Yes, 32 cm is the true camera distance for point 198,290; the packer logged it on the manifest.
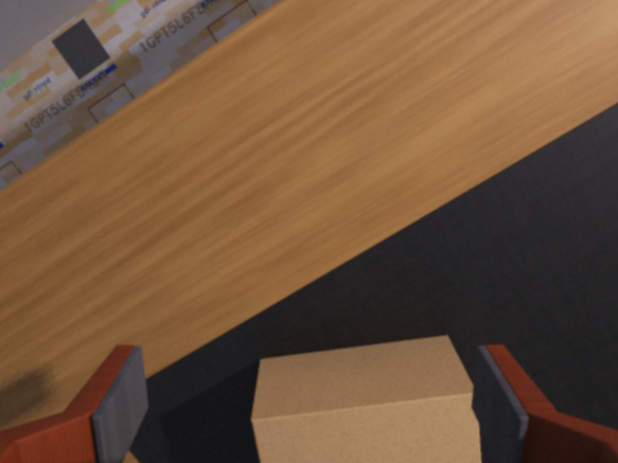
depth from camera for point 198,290 32 cm
